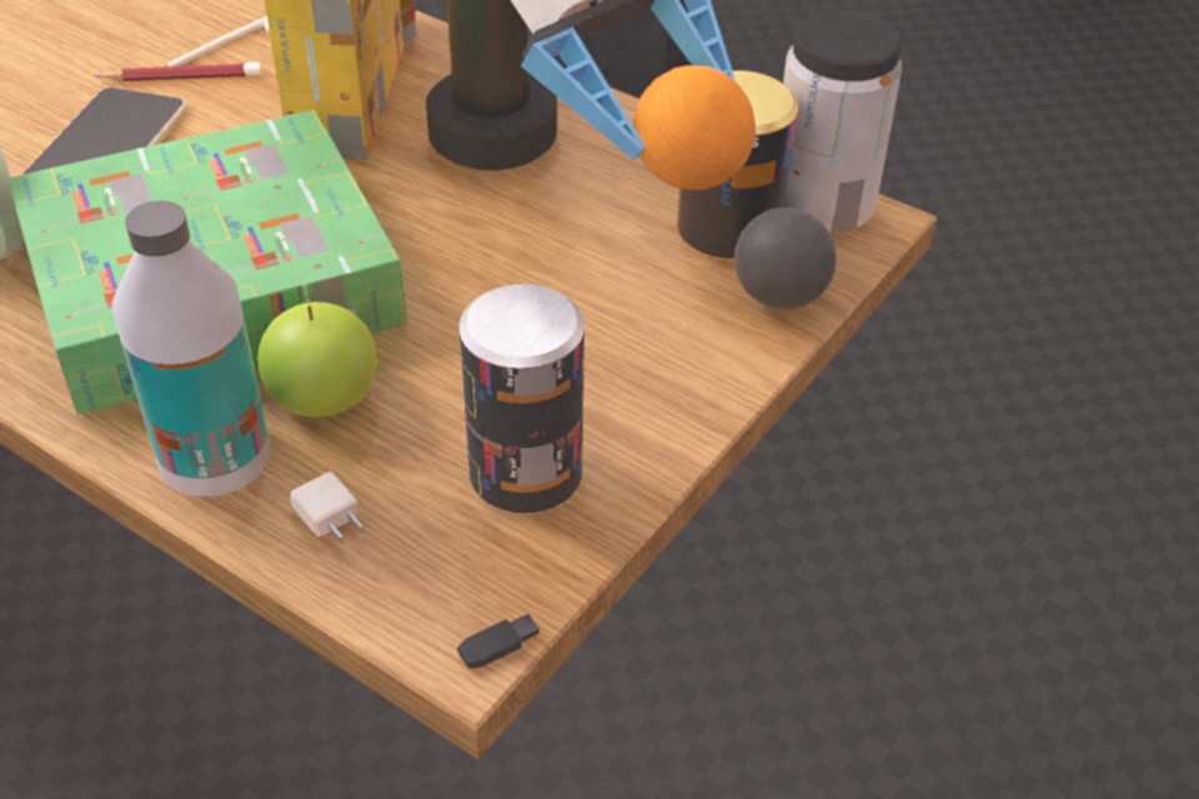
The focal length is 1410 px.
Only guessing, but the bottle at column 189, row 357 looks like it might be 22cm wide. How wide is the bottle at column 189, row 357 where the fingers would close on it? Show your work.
Distance ~ 75.3 cm
Edges: (127, 364), (246, 330)
Apparent size = sqrt((246 - 127)**2 + (364 - 330)**2) = 124 px
Actual size = distance * apparent size / focal length = 75.3 * 124 / 1410 = 6.6 cm
